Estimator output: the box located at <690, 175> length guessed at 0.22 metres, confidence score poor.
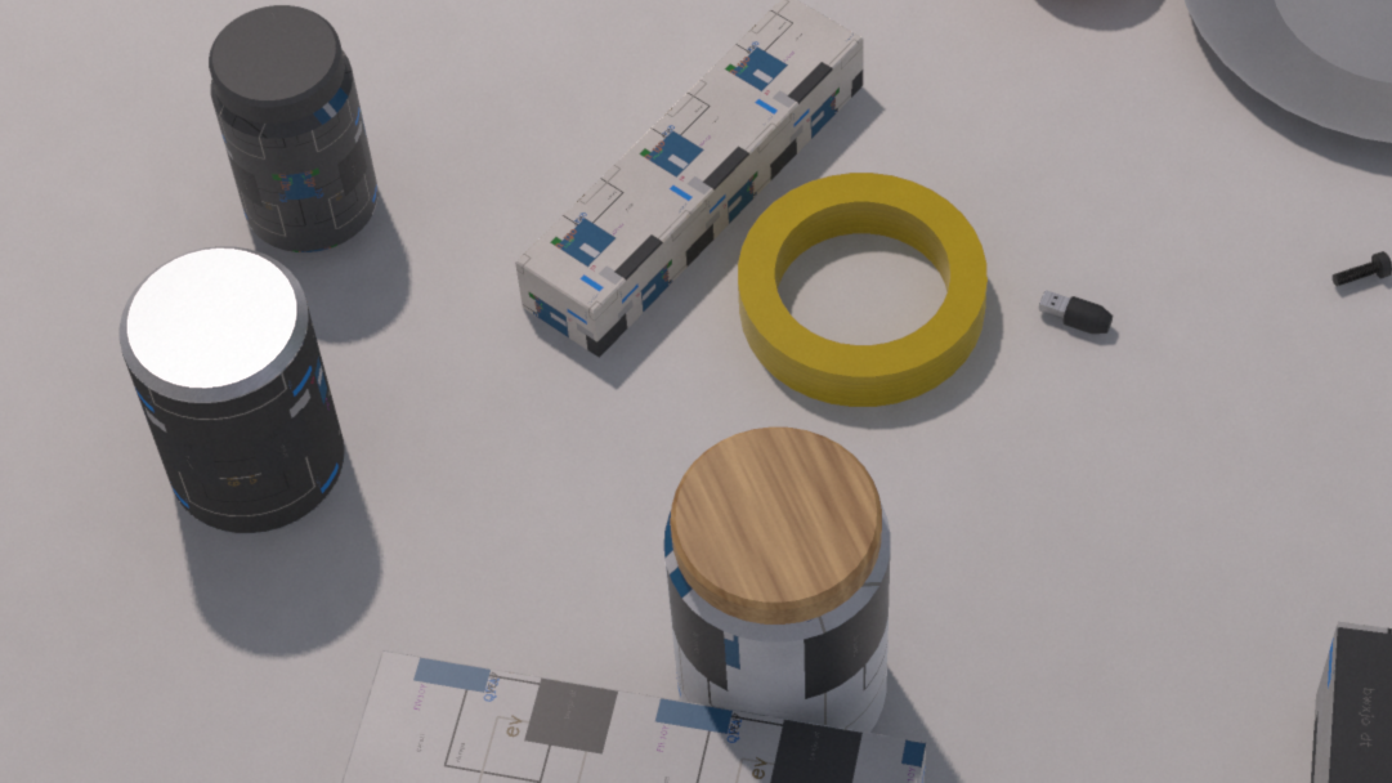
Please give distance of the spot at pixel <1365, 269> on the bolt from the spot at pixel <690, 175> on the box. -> About 0.3 metres.
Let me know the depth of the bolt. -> About 1.28 metres.
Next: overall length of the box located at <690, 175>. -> About 0.19 metres.
